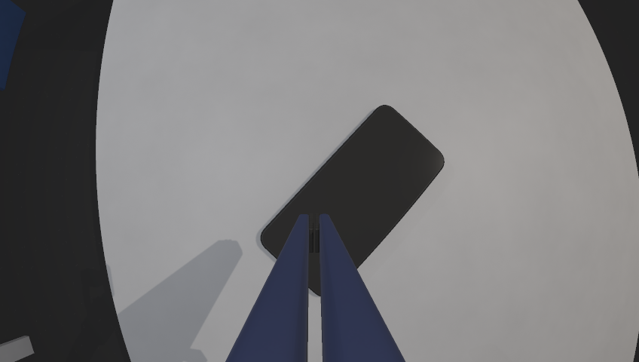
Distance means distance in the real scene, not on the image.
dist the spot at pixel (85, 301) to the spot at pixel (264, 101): 1228 millimetres
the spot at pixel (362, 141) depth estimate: 230 millimetres
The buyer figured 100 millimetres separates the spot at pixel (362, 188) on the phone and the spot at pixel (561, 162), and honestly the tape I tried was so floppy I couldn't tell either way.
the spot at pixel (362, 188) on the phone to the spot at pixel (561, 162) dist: 225 millimetres
